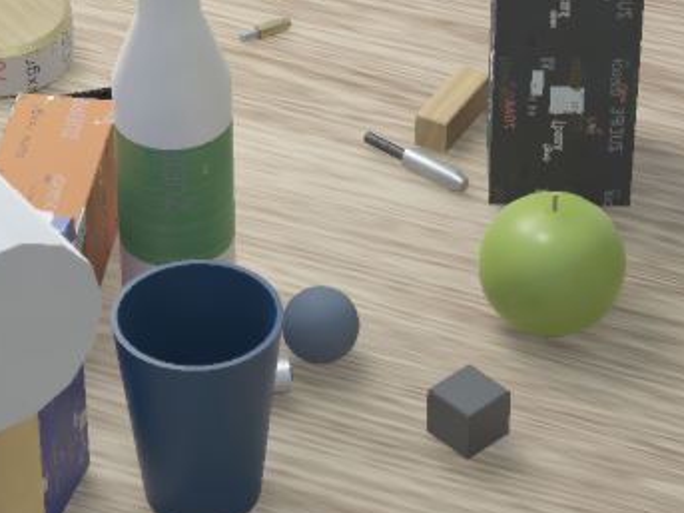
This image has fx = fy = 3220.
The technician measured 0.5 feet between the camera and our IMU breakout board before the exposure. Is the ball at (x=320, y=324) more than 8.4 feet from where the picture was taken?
No
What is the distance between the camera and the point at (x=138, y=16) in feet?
Approx. 5.2 feet
